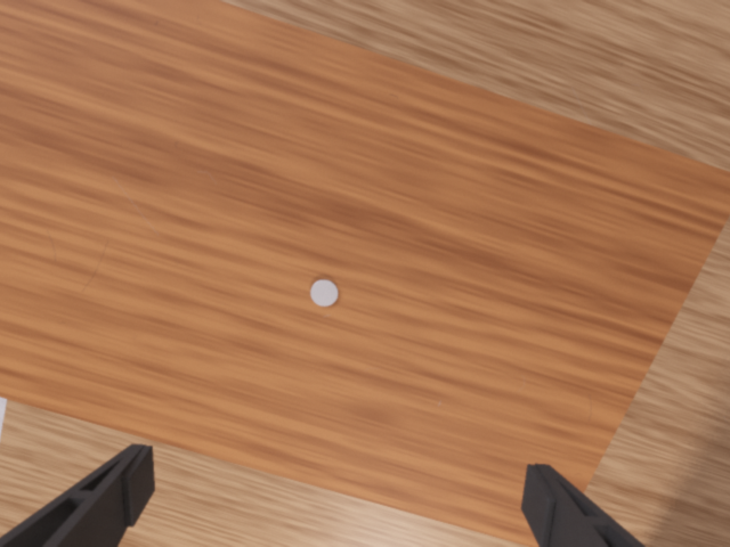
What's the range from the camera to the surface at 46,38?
27.9 cm.

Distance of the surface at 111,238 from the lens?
31 cm.

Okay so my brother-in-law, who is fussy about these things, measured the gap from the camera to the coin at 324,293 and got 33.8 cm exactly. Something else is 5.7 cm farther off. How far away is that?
39.5 cm.

